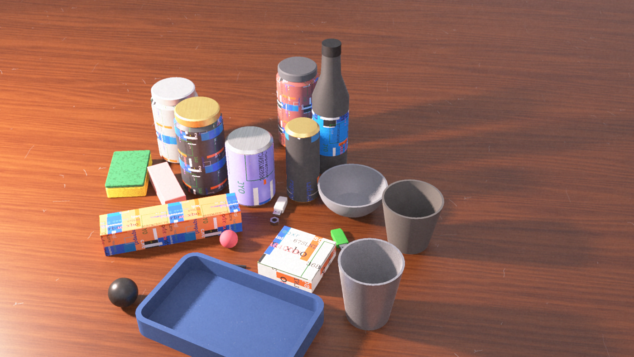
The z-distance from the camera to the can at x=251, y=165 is 41.3 in.
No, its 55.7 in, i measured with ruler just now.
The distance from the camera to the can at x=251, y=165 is 55.7 in.
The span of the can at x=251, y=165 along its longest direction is 6.7 in.
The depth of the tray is 49.2 in.
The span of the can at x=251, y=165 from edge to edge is 3.8 in.
